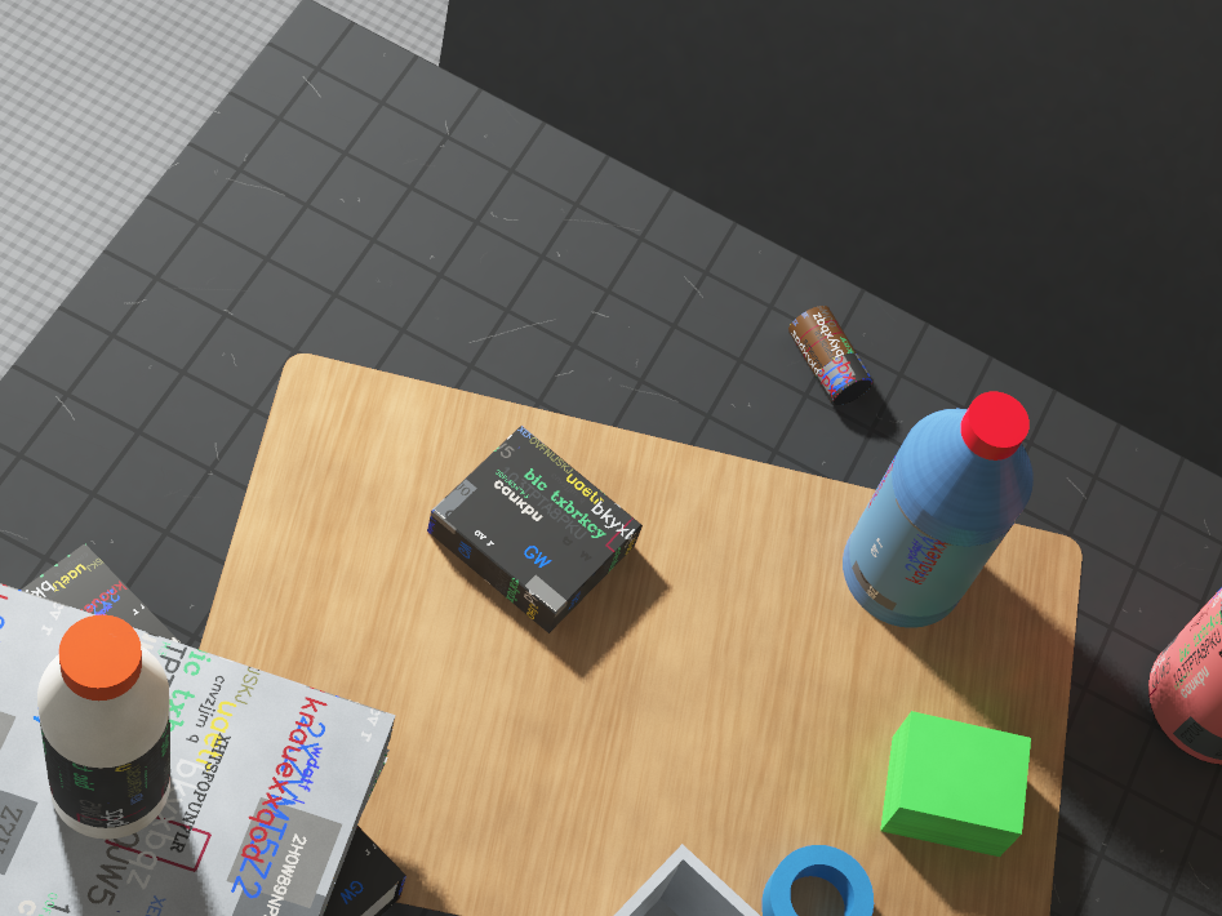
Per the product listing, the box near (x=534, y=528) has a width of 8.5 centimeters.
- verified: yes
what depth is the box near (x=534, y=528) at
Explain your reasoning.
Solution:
Actual span ≈ 8.5 cm (your figure)
Edges: (470, 474), (597, 581)
Span in pixels = sqrt((597 - 470)^2 + (581 - 474)^2) = 166 px
Focal length ≈ 2320 px
Distance = focal length * actual span / span in pixels = 2320 * 8.5 / 166 = 118.8 cm
